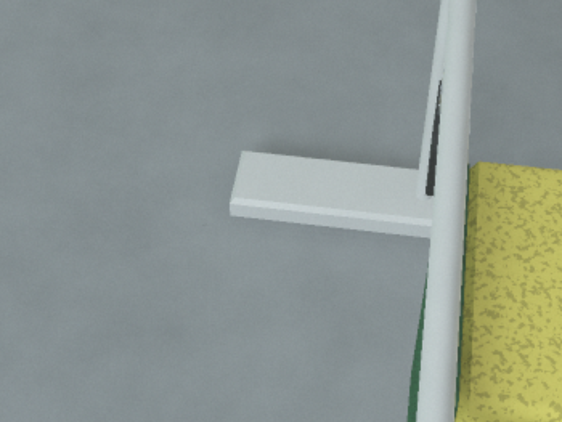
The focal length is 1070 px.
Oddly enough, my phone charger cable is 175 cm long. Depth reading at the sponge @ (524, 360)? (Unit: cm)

21 cm

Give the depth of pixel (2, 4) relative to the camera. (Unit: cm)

54 cm

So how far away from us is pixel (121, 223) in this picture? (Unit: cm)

45 cm

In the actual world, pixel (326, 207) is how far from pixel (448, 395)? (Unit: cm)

25 cm

